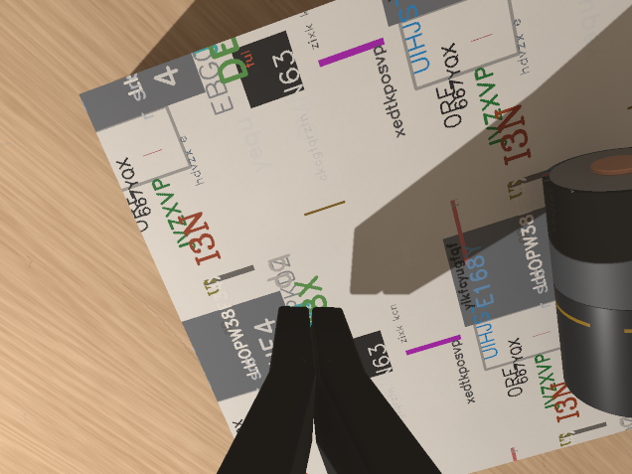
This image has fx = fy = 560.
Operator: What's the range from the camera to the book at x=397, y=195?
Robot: 153 millimeters
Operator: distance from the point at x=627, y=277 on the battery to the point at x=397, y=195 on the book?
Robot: 57 millimeters
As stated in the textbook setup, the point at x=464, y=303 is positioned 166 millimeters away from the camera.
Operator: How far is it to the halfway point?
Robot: 83 millimeters
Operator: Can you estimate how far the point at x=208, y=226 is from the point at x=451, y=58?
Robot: 77 millimeters
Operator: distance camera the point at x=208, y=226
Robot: 152 millimeters
